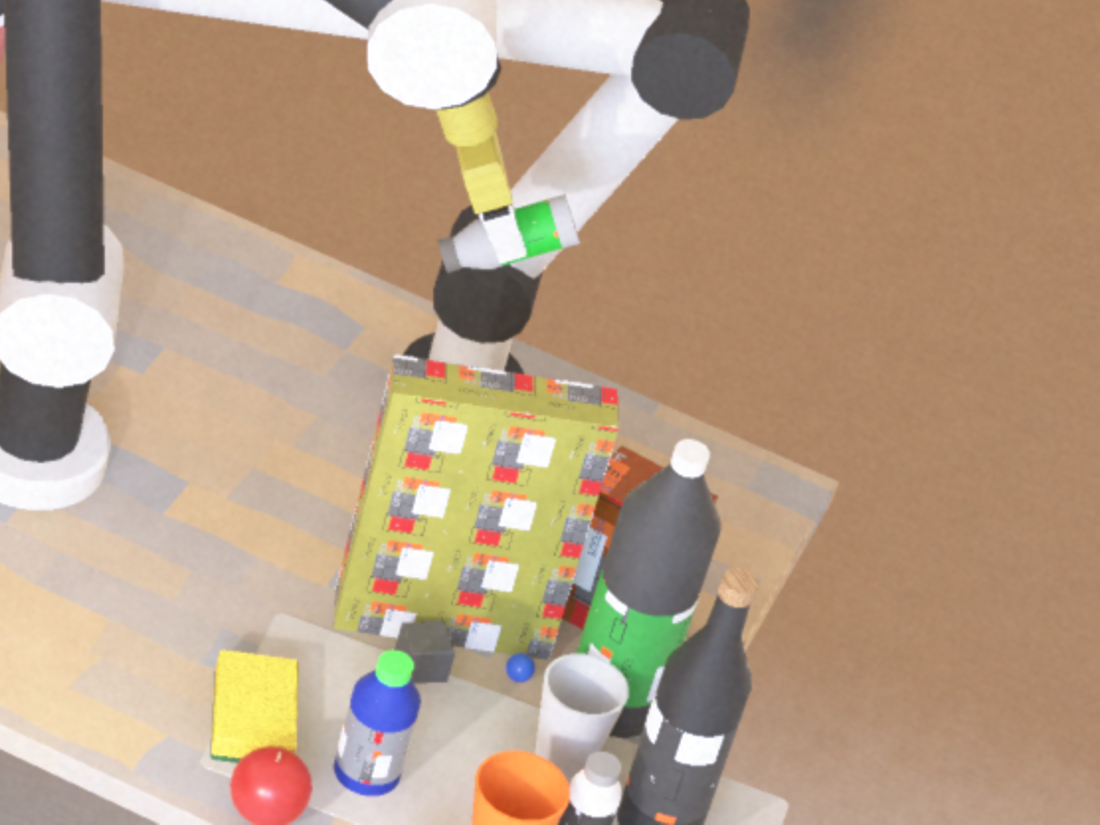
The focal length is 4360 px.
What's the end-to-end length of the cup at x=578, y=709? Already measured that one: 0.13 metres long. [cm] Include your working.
Physical size: about 13.0 cm (as stated)
So the length is 13.0 cm.
